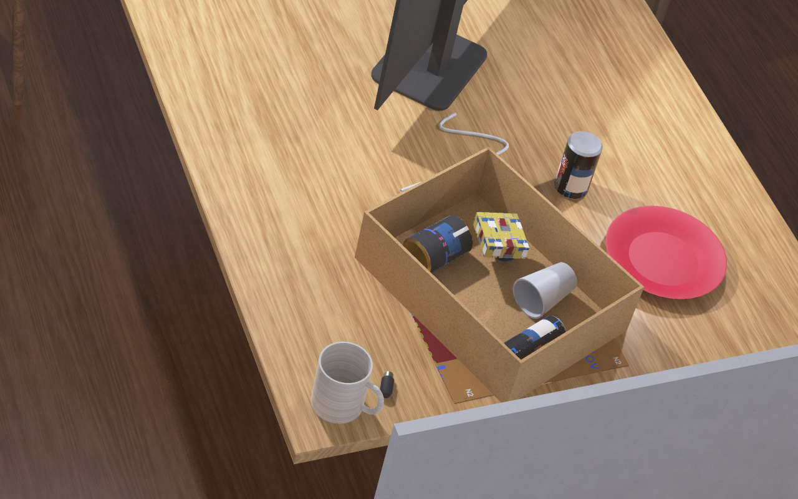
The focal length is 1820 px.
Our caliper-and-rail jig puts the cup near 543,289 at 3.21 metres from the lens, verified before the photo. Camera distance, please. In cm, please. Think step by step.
Distance from the camera = 321.0 cm (from the question)
No estimate is needed, so the answer is 321.0 cm.
